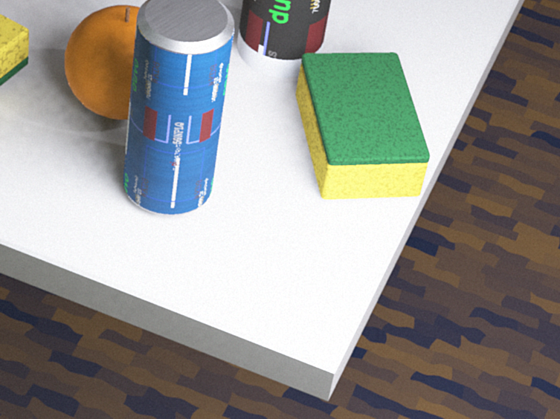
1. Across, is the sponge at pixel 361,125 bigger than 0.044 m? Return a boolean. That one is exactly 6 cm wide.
true
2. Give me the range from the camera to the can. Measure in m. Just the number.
0.793
